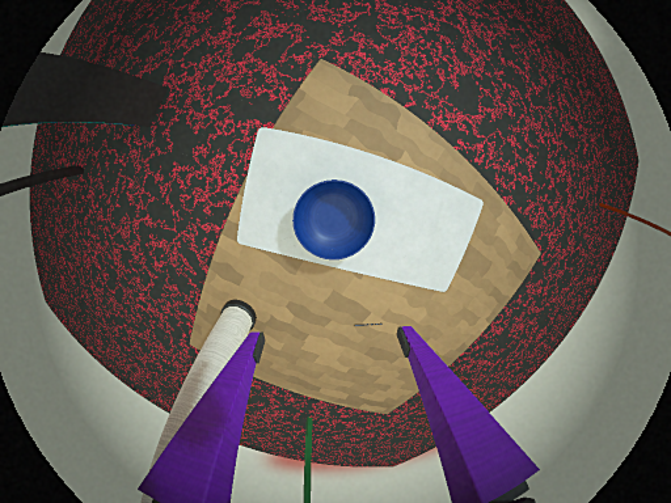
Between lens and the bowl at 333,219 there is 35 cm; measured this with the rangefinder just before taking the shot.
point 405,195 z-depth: 34 cm.
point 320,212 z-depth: 35 cm.
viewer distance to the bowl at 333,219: 35 cm.
